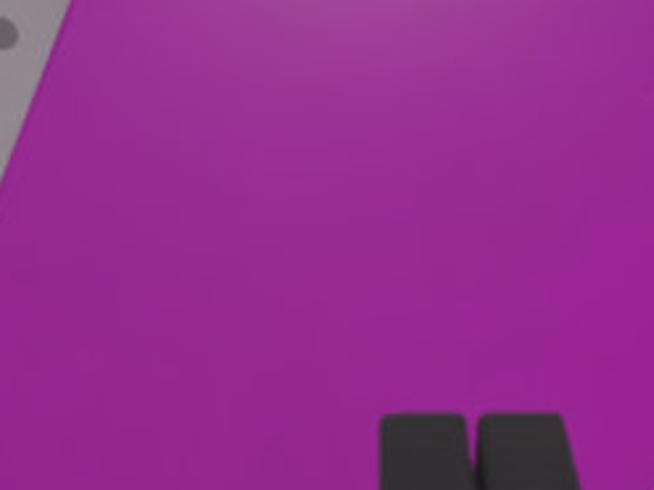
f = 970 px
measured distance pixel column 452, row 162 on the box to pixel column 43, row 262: 6.7 centimetres
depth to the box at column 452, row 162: 15 centimetres
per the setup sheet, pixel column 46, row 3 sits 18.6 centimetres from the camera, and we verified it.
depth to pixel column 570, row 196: 16.1 centimetres
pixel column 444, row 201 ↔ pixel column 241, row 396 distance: 5.4 centimetres
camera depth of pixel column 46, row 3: 18.6 centimetres
